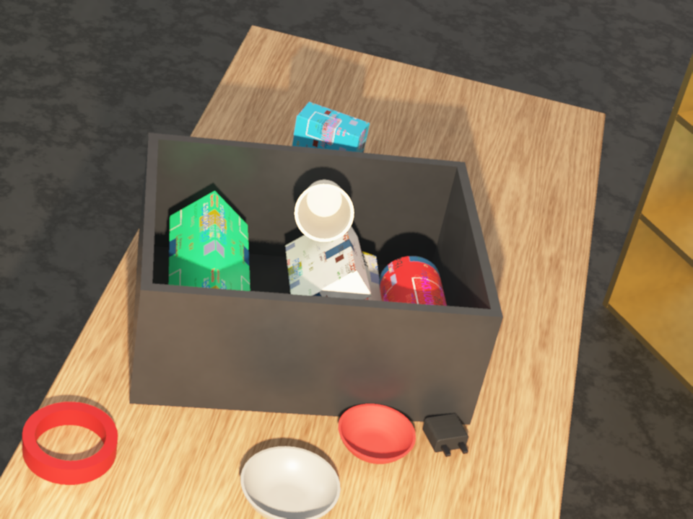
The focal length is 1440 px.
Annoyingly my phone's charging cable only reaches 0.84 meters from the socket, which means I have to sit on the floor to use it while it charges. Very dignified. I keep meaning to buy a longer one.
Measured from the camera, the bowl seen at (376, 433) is 1.66 meters away.
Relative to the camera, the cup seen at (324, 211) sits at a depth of 1.79 meters.
